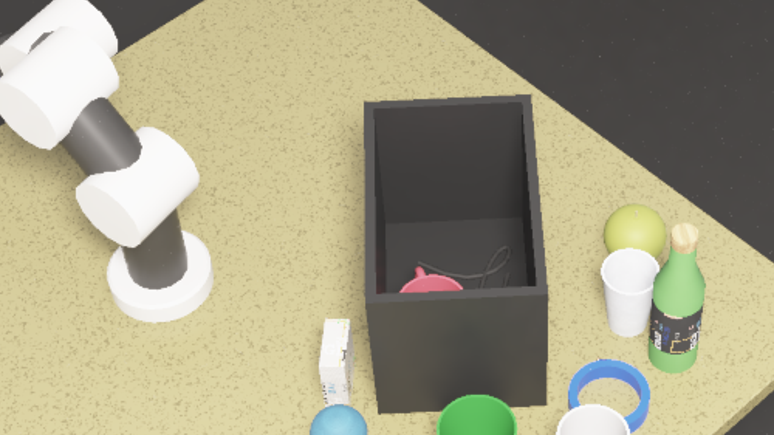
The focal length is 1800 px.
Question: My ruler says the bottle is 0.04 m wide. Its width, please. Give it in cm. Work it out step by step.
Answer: Physical size ≈ 4.0 cm (from the question)
No estimate is needed, so the answer is 4.0 cm.
